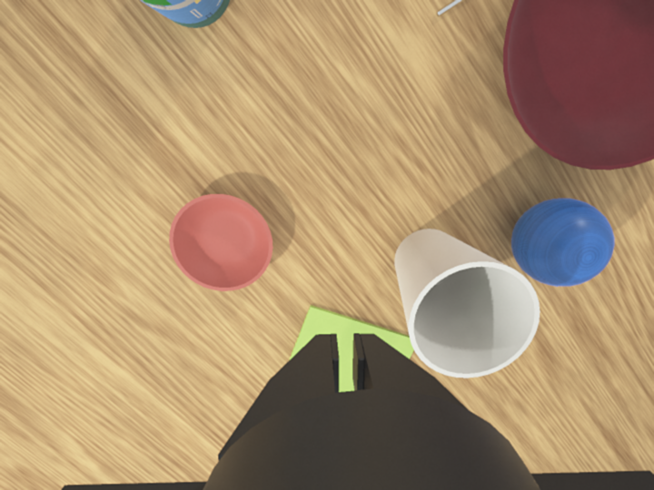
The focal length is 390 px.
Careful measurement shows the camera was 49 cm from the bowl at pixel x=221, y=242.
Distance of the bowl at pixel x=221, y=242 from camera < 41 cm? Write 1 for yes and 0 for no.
0

